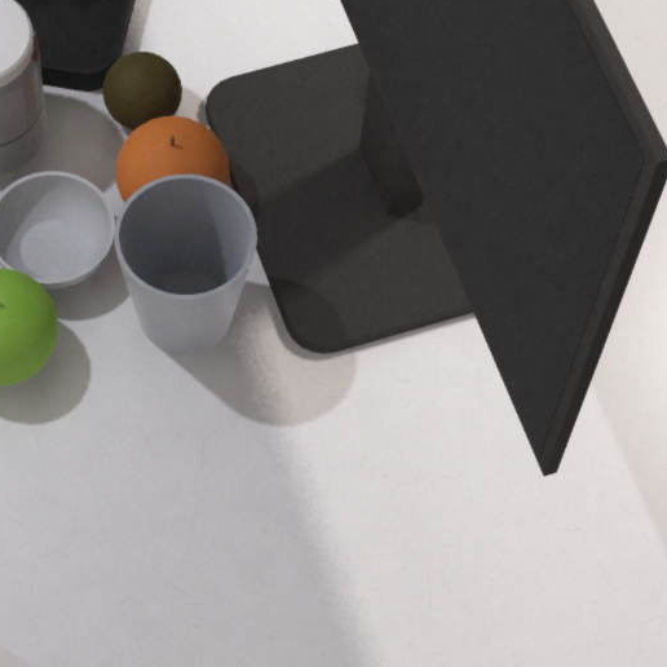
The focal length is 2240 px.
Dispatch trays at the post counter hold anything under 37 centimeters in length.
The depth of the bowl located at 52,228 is 150 centimeters.
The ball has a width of 5 centimeters.
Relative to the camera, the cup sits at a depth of 147 centimeters.
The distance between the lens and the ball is 150 centimeters.
